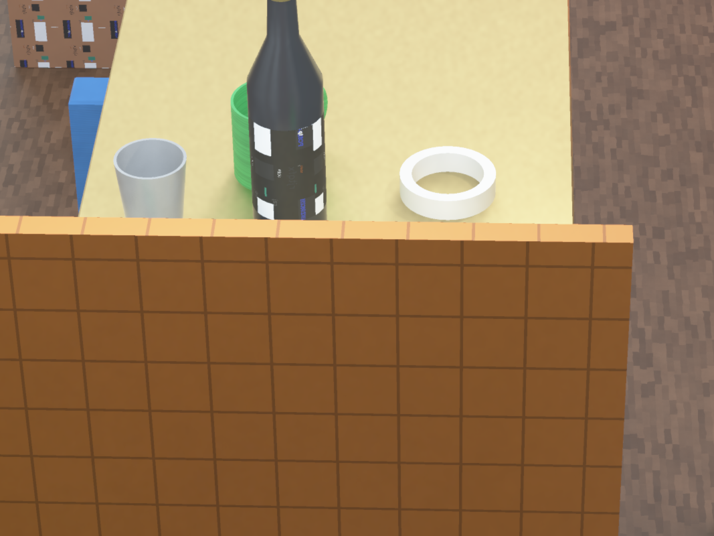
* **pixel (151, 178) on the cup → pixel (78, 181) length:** 140 cm
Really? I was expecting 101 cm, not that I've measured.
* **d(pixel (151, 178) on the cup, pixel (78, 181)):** 140 cm
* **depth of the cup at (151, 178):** 275 cm
